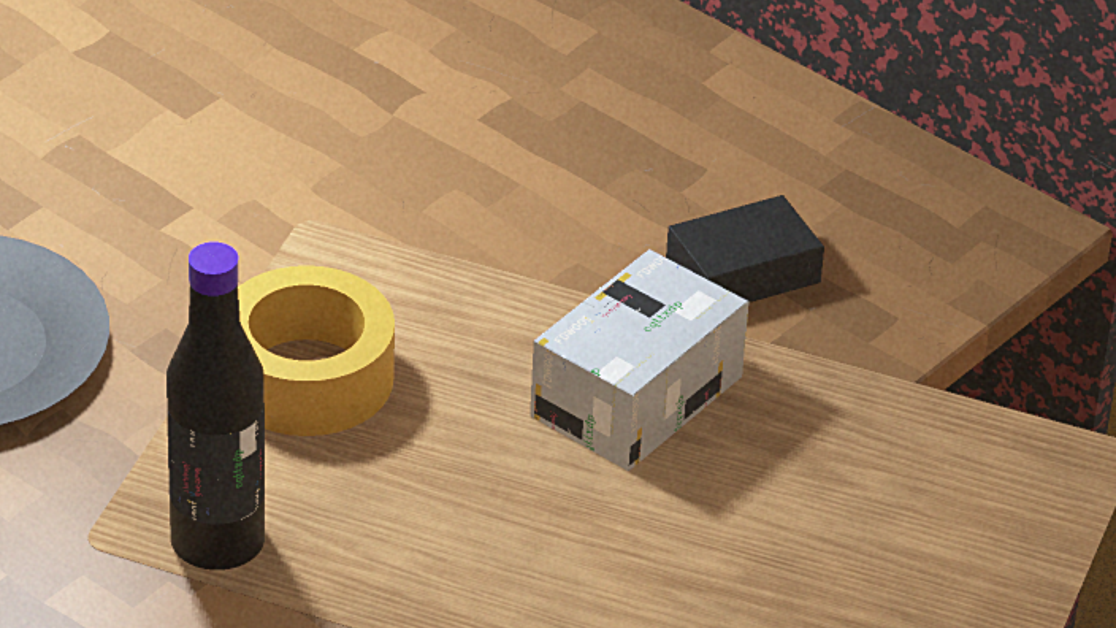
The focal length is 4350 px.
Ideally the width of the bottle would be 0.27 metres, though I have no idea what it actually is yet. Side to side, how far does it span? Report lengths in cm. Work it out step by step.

Distance ≈ 265.8 cm
Endpoints: (167, 406), (263, 406)
Apparent size = 263 - 167 = 96 px
Physical size = distance × apparent size / focal length = 265.8 × 96 / 4350 = 5.9 cm
